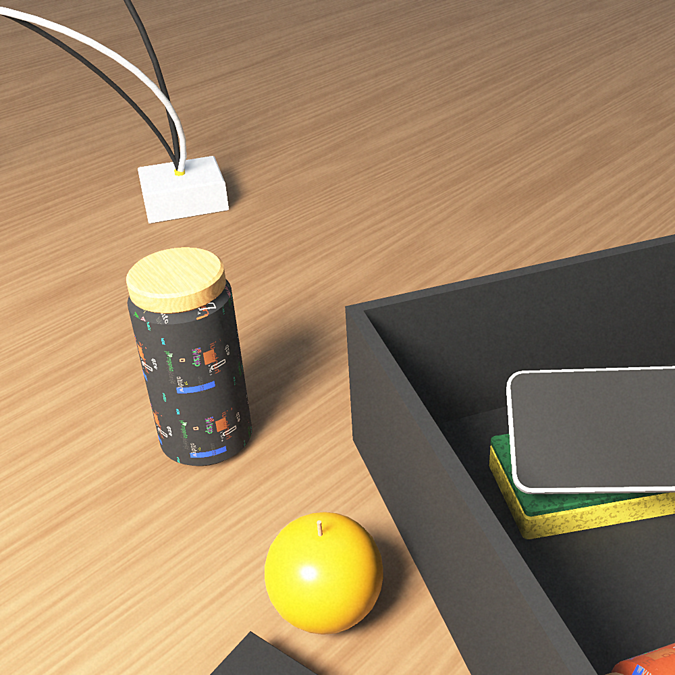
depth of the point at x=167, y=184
The distance between the lens and the point at x=167, y=184 is 93.9 centimeters.
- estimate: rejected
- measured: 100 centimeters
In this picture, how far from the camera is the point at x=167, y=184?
The distance from the camera to the point at x=167, y=184 is 100 centimeters.
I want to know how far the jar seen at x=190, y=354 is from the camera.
The camera is separated from the jar seen at x=190, y=354 by 58.7 centimeters.
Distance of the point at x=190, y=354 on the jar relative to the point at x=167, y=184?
Measured point to point, the point at x=190, y=354 on the jar and the point at x=167, y=184 are 46.7 centimeters apart.
